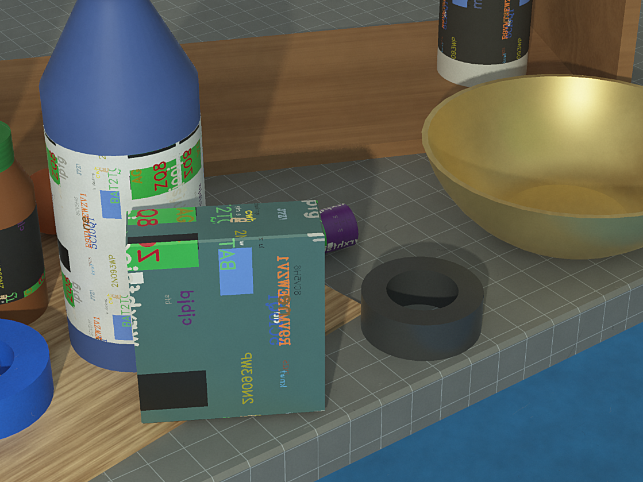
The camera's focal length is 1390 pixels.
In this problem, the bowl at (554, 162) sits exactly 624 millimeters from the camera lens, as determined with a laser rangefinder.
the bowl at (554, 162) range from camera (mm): 624
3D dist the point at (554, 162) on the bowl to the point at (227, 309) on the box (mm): 223
